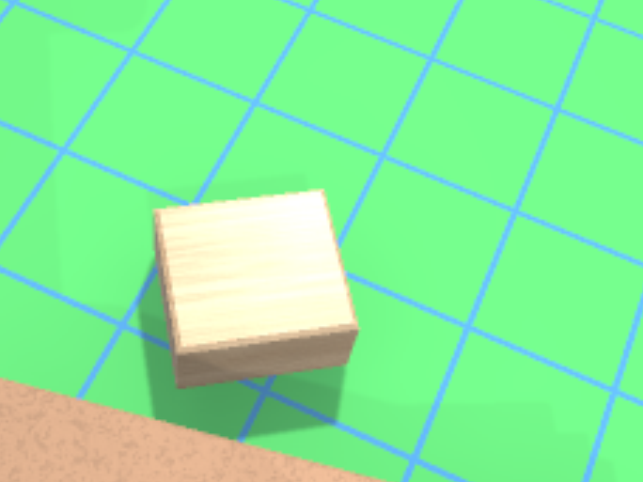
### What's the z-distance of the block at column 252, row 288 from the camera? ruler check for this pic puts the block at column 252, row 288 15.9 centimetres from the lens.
15.9 centimetres

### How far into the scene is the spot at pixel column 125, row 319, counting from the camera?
approximately 17 centimetres

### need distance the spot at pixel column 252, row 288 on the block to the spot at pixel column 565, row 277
approximately 5.6 centimetres

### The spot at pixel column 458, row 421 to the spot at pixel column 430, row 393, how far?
approximately 0.6 centimetres

